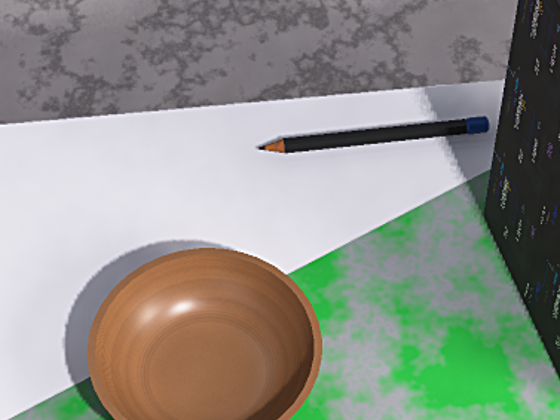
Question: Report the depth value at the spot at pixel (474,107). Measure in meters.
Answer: The depth is 0.716 m.

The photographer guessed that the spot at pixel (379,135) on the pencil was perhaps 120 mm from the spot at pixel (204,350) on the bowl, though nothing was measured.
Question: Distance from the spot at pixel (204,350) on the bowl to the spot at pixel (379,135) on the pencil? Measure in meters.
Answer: Looks like 0.123 m.

